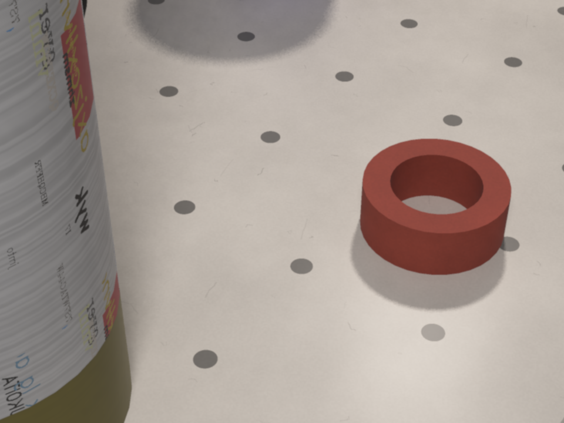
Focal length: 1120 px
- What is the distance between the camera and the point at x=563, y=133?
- The point at x=563, y=133 is at a depth of 437 millimeters.
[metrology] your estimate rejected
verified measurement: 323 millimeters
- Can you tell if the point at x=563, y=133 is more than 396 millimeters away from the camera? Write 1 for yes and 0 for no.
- 0
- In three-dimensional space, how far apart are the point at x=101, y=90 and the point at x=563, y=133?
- The segment joining the point at x=101, y=90 and the point at x=563, y=133 has a length of 137 millimeters.
